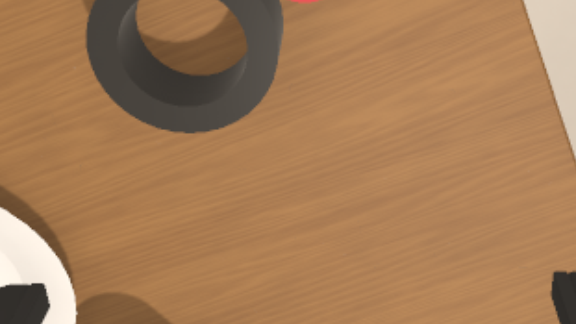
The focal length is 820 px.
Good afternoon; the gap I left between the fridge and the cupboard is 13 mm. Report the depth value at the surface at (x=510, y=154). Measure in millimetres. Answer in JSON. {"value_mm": 565}
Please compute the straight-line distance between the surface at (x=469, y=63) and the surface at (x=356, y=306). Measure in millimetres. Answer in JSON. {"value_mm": 215}
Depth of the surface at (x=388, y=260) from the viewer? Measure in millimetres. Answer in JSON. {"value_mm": 615}
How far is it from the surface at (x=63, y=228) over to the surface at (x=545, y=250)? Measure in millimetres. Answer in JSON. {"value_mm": 353}
